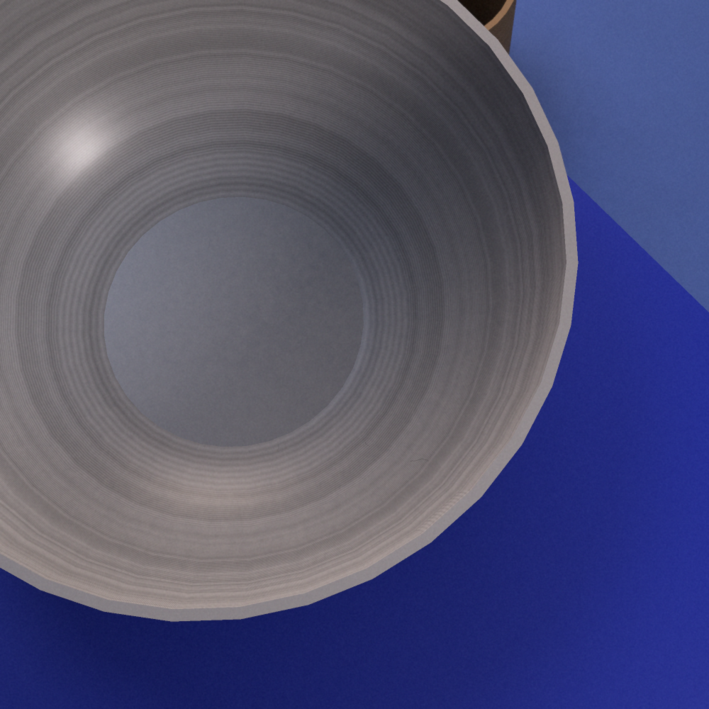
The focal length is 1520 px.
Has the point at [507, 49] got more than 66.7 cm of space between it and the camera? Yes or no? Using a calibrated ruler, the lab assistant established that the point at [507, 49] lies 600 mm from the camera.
no

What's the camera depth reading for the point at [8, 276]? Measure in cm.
35

